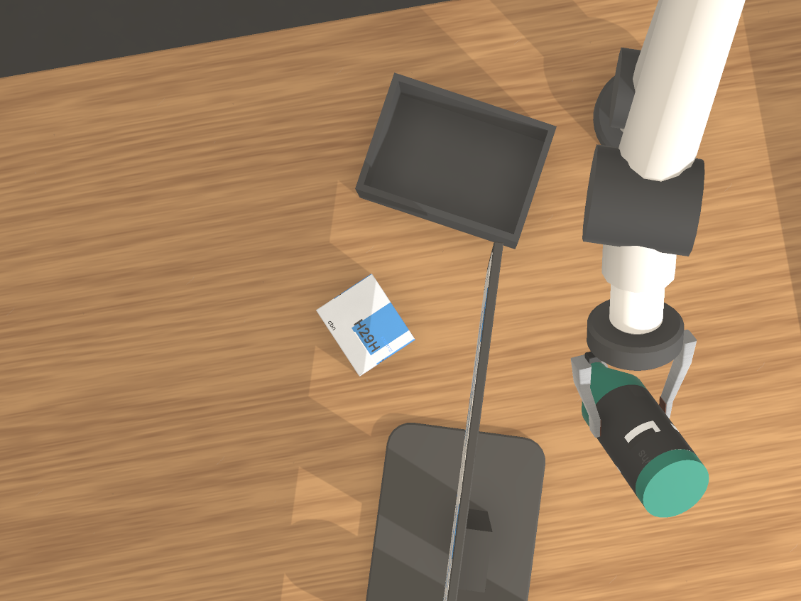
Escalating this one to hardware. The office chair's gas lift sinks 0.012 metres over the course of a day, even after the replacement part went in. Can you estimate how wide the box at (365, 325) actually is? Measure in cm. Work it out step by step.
Depth: about 188.3 cm
Opposite edges: (338, 343), (392, 307)
Size in the image = sqrt((392 - 338)^2 + (343 - 307)^2) = 65 px
Focal length: about 1780 px
True size = depth * size in the image / focal length = 188.3 * 65 / 1780 = 6.9 cm
